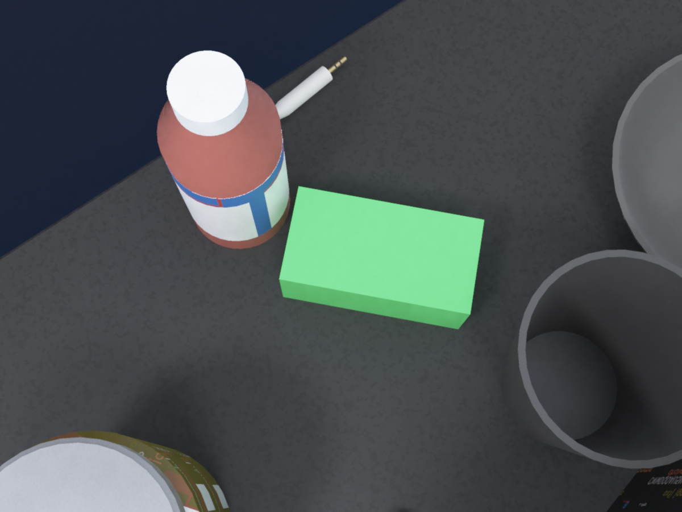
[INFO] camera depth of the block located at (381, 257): 0.415 metres
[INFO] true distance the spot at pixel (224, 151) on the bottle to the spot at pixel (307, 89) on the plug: 0.133 metres
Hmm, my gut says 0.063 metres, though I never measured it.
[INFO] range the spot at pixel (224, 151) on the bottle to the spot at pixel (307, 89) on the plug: 0.133 metres
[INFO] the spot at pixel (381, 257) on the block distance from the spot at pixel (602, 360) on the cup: 0.127 metres
